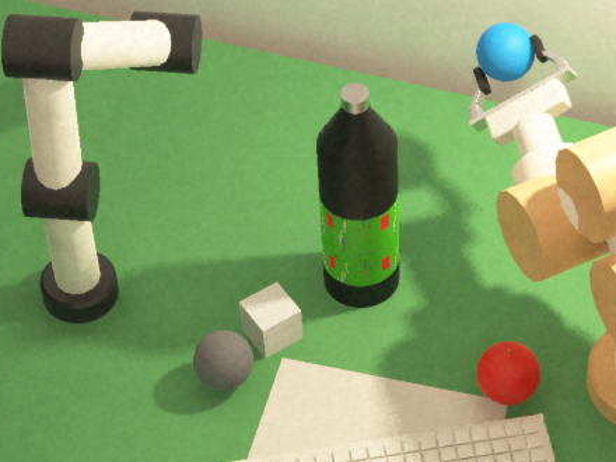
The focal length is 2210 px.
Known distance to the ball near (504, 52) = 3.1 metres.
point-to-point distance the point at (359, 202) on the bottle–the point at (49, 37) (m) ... 0.48
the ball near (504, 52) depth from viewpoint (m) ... 3.1
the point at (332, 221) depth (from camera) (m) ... 3.08
